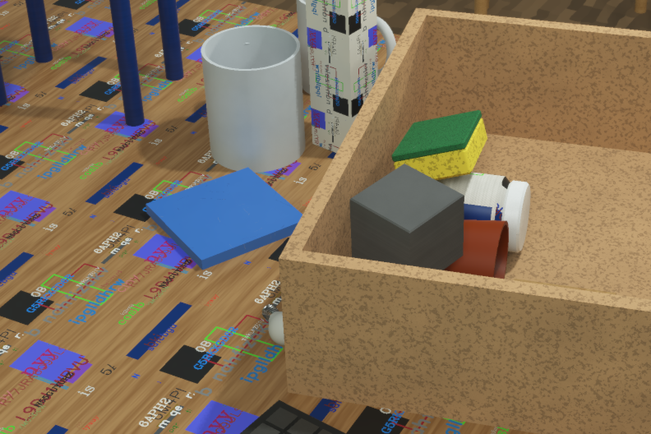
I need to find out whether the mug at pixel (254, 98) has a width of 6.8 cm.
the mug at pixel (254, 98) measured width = 8.6 cm
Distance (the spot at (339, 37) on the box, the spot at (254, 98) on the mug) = 9.2 cm
